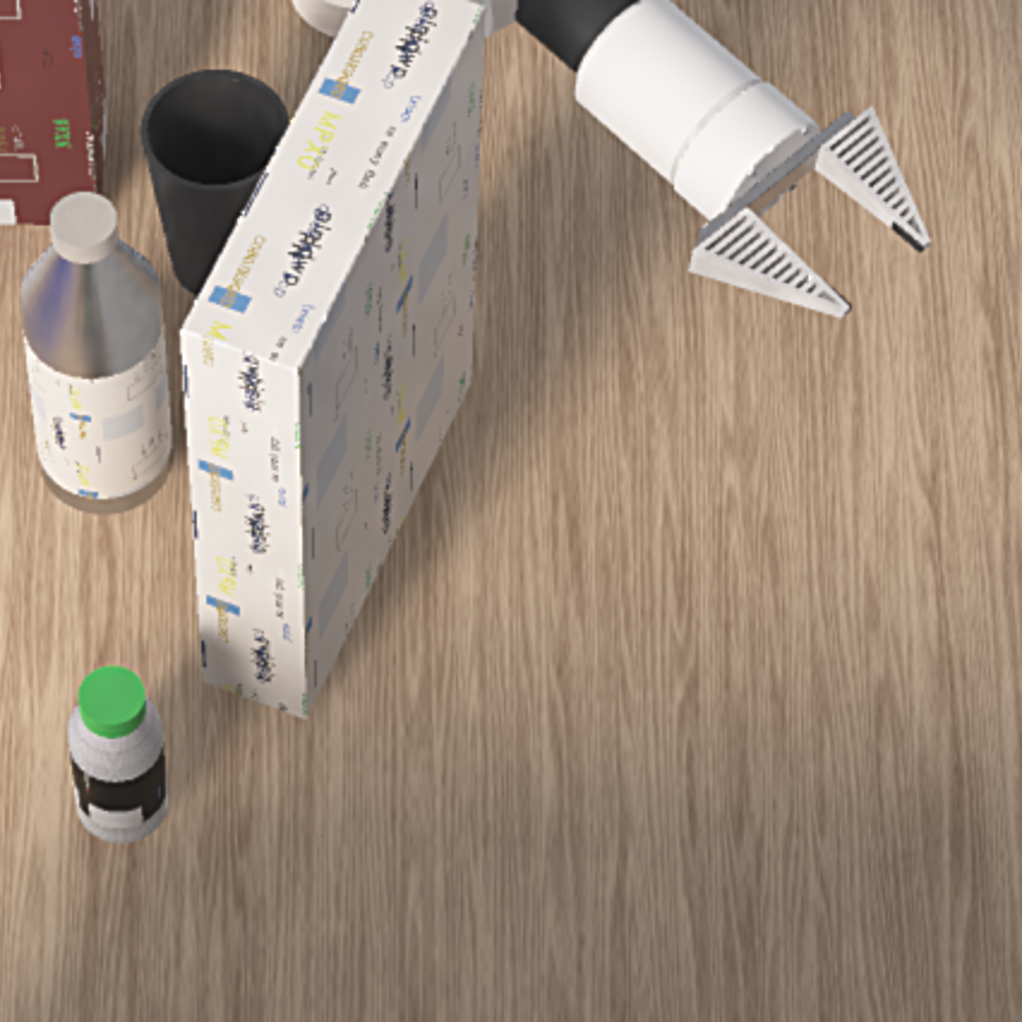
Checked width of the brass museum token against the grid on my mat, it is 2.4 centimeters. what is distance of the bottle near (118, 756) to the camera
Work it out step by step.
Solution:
True size ≈ 4.2 cm
Endpoints: (70, 758), (163, 749)
Size in pixels = √((163 − 70)² + (758 − 749)²) = 93 px
Focal length ≈ 4440 px
Depth = focal length × true size ÷ size in pixels = 4440 × 4.2 ÷ 93 = 200.5 cm
